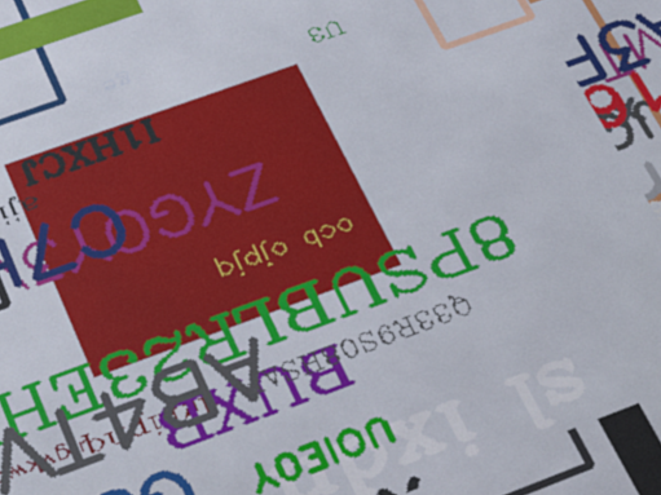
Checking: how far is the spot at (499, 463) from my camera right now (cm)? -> 98.9 cm
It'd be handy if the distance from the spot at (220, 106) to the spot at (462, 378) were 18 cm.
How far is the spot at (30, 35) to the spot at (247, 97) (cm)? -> 10.5 cm
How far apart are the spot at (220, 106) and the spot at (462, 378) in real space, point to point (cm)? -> 17.5 cm
